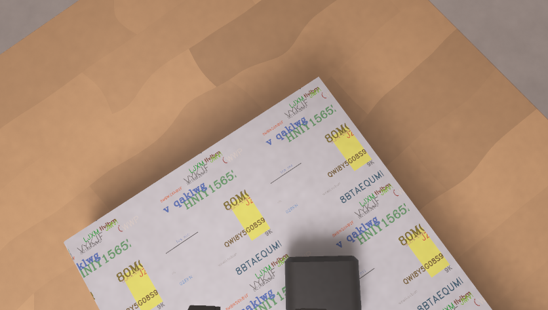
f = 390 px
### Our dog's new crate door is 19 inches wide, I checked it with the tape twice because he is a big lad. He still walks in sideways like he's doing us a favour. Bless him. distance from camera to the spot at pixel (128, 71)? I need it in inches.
Close to 10 inches.

